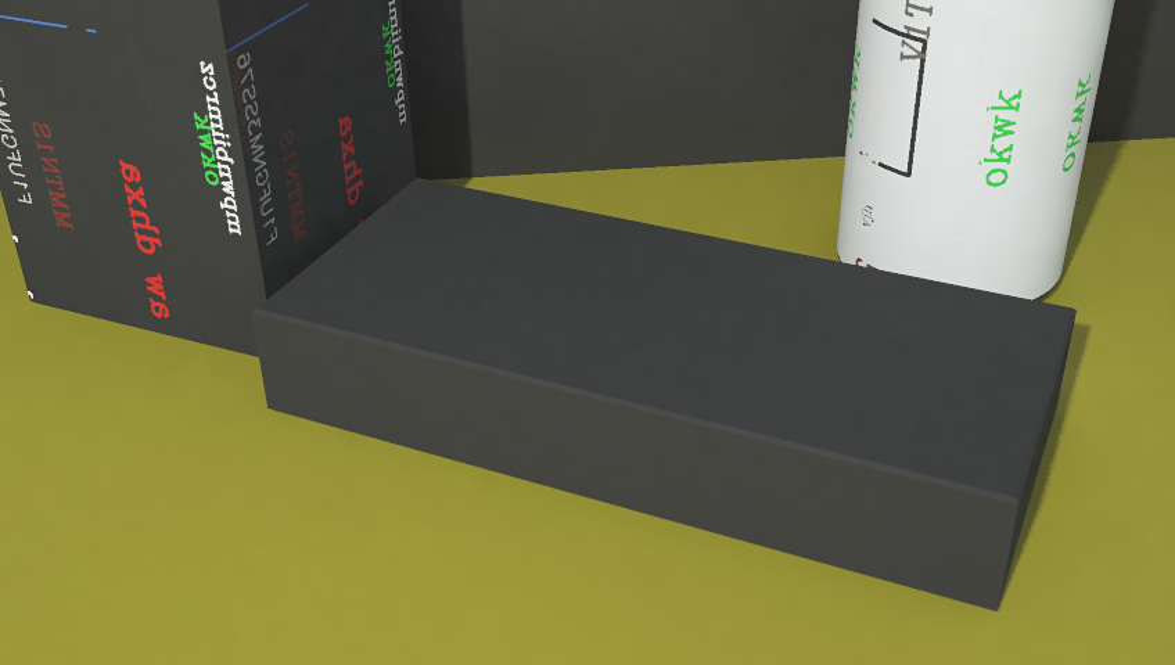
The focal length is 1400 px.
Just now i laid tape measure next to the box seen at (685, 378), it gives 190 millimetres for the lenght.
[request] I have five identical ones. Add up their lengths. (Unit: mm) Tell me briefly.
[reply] That comes to 950 millimetres.
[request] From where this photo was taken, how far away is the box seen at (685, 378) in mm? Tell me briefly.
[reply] The depth is 323 millimetres.
